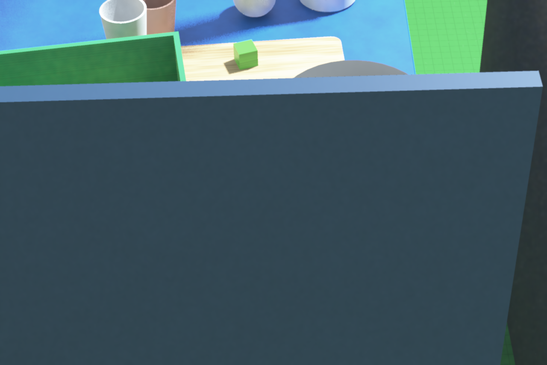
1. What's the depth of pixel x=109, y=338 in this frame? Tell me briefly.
The distance from the camera to pixel x=109, y=338 is 1195 mm.
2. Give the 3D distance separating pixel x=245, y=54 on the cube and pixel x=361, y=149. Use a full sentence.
A string stretched from pixel x=245, y=54 on the cube to pixel x=361, y=149 would measure 813 mm.
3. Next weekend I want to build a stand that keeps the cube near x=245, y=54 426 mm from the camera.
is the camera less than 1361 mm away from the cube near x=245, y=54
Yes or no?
No.
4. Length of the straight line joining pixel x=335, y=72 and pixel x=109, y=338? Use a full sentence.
The direct distance between pixel x=335, y=72 and pixel x=109, y=338 works out to 726 mm.
